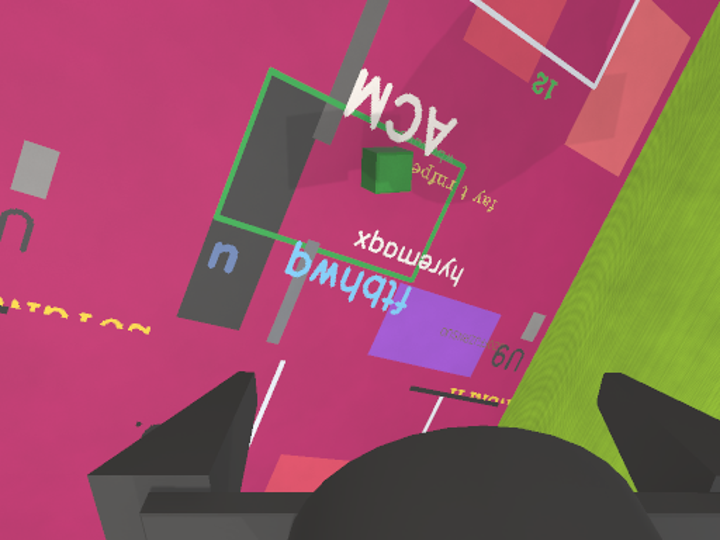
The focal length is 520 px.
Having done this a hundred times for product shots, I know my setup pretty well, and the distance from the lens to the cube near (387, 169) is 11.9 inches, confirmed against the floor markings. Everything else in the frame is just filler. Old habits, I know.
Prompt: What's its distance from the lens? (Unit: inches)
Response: That's 11.9 inches.

